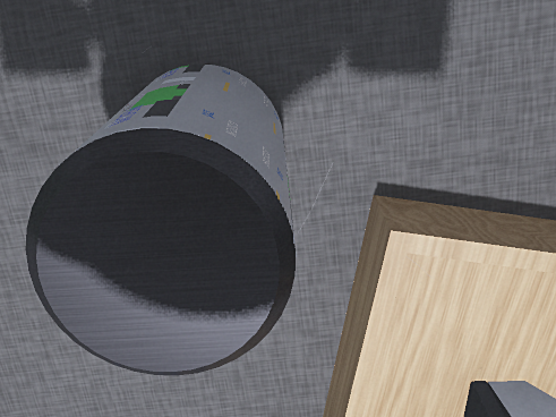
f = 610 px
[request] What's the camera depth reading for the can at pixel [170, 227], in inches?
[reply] 5.5 inches
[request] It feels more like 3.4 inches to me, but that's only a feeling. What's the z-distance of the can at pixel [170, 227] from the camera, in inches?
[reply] 5.5 inches
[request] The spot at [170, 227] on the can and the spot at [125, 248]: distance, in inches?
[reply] 0.5 inches
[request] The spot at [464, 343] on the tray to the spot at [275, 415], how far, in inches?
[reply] 3.9 inches
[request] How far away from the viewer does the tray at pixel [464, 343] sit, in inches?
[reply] 11.5 inches
